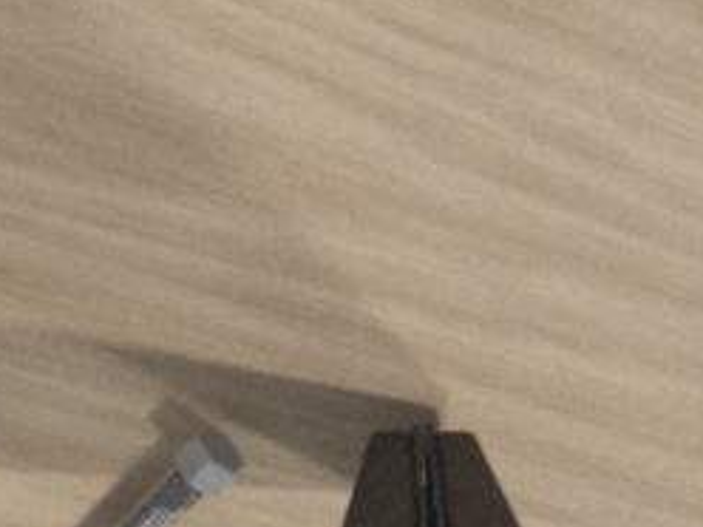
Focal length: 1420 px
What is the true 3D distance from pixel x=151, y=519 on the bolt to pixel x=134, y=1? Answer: 56 millimetres
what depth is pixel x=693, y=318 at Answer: 152 millimetres
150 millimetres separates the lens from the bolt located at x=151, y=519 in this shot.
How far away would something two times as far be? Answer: 300 millimetres
